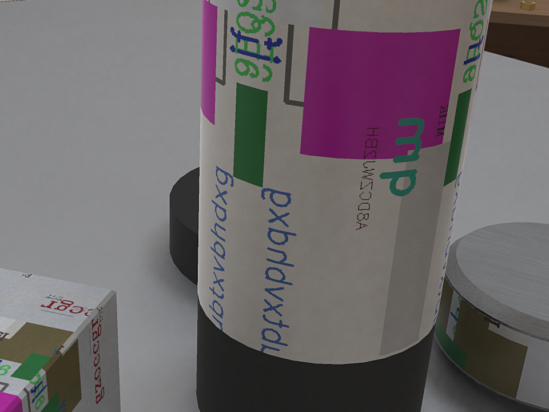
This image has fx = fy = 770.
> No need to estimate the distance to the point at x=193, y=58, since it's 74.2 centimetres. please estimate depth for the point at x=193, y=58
74.2 centimetres
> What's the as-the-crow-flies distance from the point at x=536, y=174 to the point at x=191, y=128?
24.4 centimetres
